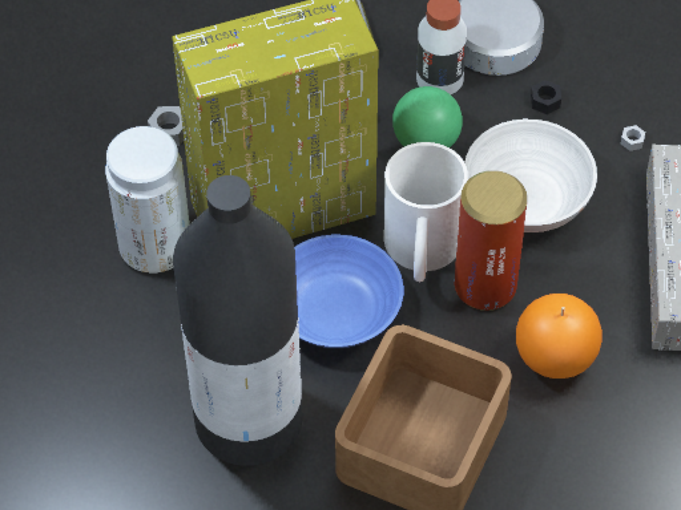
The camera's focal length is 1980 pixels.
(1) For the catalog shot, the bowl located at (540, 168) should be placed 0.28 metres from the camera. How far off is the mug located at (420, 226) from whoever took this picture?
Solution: 1.62 metres.
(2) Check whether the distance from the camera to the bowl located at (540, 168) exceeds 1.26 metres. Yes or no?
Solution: Yes.
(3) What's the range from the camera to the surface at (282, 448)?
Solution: 1.58 metres.
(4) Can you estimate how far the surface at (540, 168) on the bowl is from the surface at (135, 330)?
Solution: 0.39 metres.
